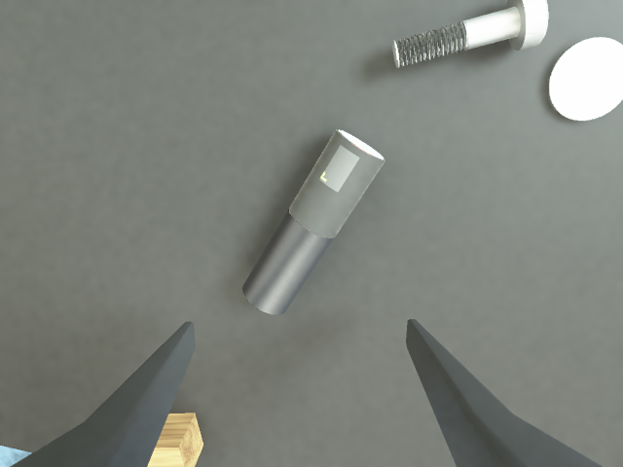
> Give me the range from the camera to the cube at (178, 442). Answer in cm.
17 cm.
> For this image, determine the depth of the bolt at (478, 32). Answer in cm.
11.3 cm.
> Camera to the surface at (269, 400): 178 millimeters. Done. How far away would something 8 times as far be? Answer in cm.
142.4 cm.
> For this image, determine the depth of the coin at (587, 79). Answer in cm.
12.3 cm.
